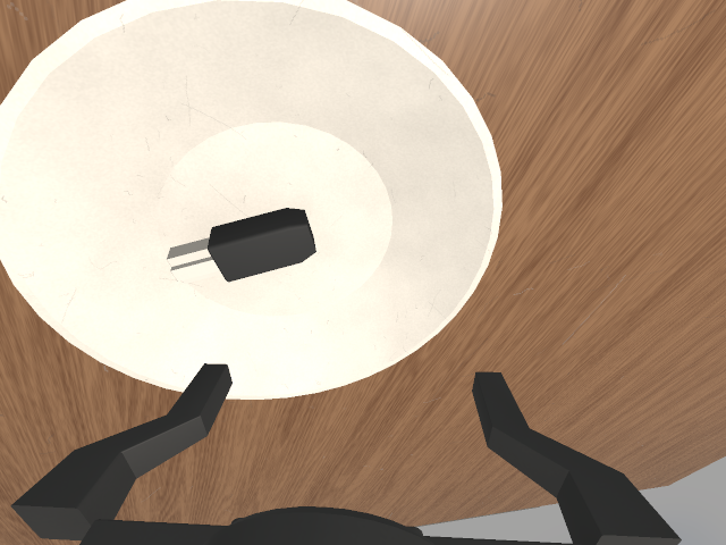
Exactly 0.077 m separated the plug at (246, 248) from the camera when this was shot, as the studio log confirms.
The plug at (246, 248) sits 0.077 m from the camera.
